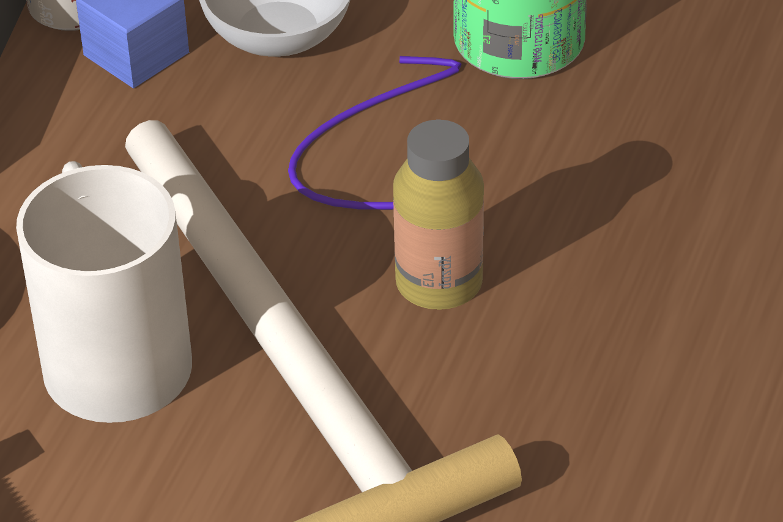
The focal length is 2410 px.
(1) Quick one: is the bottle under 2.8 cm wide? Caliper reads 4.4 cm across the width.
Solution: No.
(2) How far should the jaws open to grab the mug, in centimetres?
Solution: 7.3
